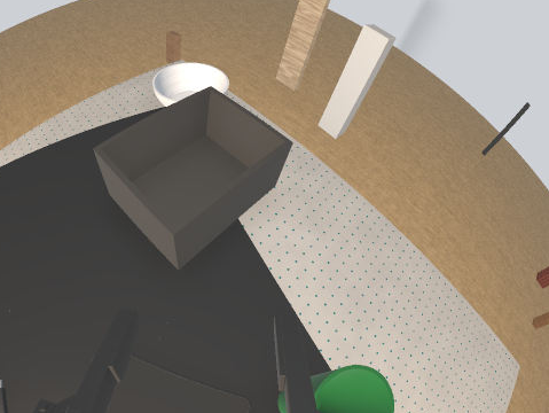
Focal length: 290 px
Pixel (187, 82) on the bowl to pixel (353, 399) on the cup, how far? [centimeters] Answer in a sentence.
The direct distance between pixel (187, 82) on the bowl and pixel (353, 399) on the cup works out to 50 cm.
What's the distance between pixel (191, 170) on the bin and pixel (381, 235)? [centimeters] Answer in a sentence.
Going straight from pixel (191, 170) on the bin to pixel (381, 235) covers 28 cm.
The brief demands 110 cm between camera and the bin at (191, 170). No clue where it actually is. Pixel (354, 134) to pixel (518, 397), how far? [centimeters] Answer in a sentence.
Going straight from pixel (354, 134) to pixel (518, 397) covers 225 cm.
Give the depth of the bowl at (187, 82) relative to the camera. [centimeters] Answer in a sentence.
The camera sees the bowl at (187, 82) at a depth of 45 cm.
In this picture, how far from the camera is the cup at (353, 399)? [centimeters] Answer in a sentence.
The z-distance from the camera to the cup at (353, 399) is 20 cm.
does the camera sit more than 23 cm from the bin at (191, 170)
Yes
